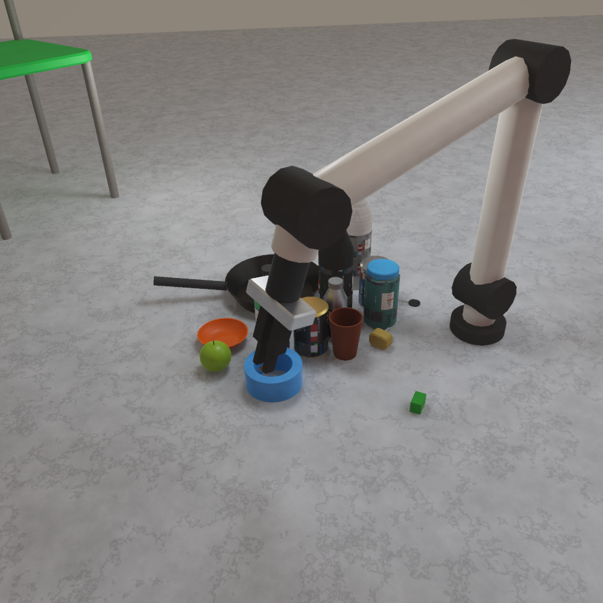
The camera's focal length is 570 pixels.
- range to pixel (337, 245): 1176 millimetres
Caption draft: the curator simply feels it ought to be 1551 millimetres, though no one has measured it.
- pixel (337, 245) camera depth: 1176 millimetres
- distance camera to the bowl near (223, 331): 1274 millimetres
